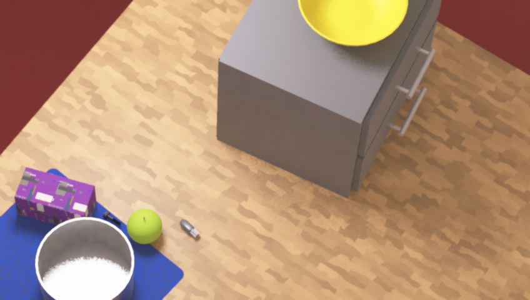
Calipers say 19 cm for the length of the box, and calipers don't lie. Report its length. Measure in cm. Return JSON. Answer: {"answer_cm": 19}
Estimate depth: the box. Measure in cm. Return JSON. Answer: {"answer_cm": 436}
